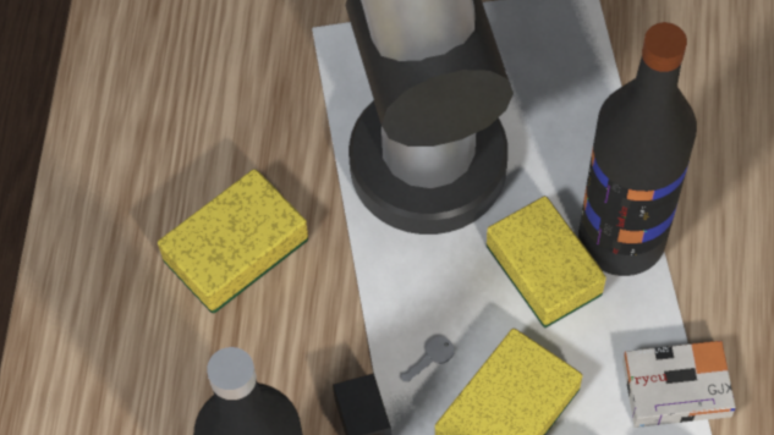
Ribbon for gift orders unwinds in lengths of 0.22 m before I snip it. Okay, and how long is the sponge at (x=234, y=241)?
0.11 m.

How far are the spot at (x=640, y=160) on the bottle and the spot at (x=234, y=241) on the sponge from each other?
0.36 m.

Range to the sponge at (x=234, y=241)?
1.46 m.

